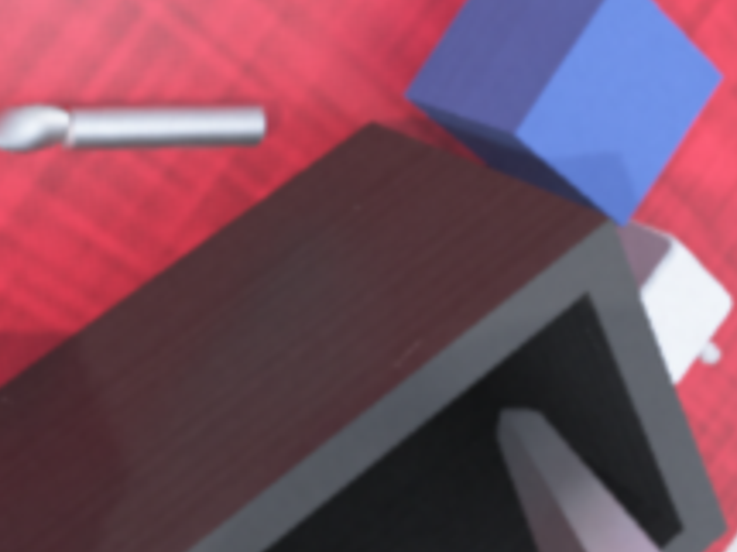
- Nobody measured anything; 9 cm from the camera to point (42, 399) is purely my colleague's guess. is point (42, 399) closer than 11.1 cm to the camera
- No.
